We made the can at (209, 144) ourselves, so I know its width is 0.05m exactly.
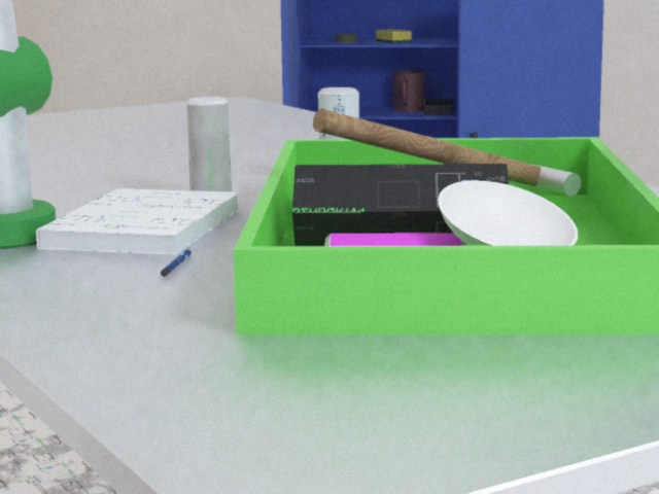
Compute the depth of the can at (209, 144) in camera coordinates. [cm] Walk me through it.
True size ≈ 5.0 cm, as given
Endpoints: (188, 145), (230, 144)
Size in the image = √((230 - 188)² + (145 - 144)²) = 42 px
Focal length ≈ 1310 px
Distance = focal length · true size / size in the image = 1310 · 5.0 / 42 = 156.0 cm
